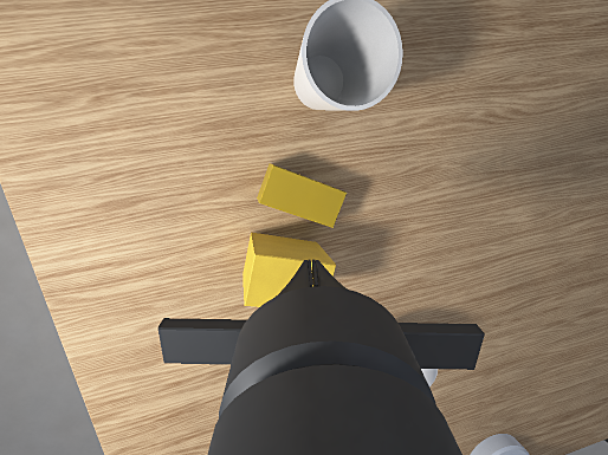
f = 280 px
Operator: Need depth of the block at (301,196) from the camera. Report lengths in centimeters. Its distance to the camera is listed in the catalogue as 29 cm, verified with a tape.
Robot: 29 cm
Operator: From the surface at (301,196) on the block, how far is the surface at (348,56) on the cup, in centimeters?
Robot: Approximately 14.7 cm
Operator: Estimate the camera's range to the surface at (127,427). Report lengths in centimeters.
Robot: Approximately 35.3 cm
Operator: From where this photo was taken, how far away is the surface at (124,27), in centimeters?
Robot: Approximately 24 cm
